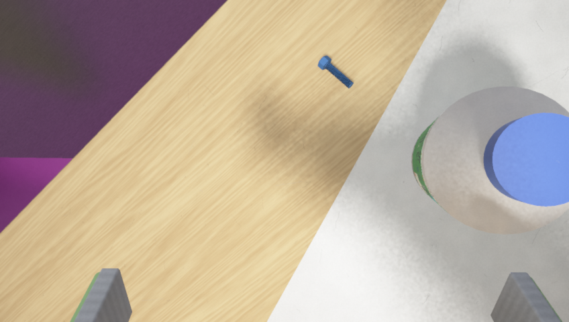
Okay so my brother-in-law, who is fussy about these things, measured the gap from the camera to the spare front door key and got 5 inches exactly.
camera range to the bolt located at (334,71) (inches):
11.7
